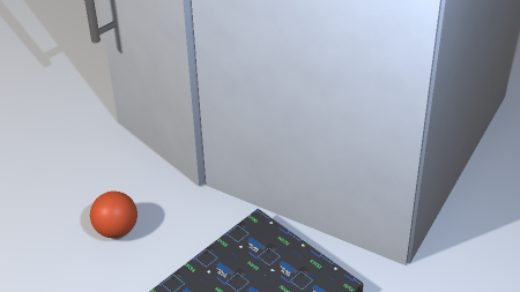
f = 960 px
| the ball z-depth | 1133 millimetres |
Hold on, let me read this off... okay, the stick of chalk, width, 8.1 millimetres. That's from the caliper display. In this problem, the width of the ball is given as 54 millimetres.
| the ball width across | 54 millimetres |
